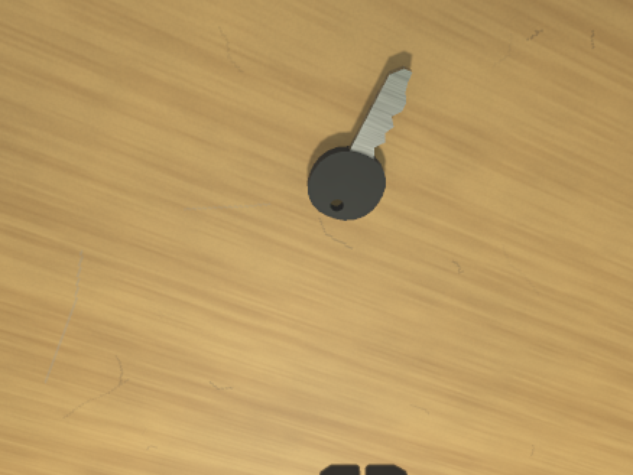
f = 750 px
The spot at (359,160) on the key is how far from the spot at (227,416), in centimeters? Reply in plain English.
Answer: Around 11.1cm.
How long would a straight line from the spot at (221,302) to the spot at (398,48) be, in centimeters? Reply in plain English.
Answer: About 9.6cm apart.
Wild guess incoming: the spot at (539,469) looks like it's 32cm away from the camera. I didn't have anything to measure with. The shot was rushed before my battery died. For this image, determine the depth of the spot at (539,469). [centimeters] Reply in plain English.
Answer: About 29.2cm from the camera.
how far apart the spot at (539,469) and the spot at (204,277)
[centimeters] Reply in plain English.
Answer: ~15.7cm
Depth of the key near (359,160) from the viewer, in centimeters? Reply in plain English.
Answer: The depth is 21.2cm.
